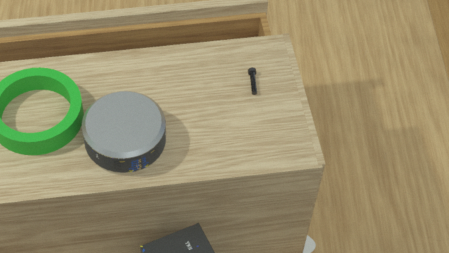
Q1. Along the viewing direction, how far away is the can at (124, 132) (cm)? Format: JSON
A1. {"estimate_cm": 81.4}

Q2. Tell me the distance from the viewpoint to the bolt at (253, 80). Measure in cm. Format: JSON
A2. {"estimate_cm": 88.8}

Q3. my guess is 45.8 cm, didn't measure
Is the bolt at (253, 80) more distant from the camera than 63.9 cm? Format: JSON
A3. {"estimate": true}

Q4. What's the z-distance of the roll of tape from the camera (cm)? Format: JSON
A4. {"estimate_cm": 87.9}

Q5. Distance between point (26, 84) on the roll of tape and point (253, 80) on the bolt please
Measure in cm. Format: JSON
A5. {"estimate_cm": 24.6}

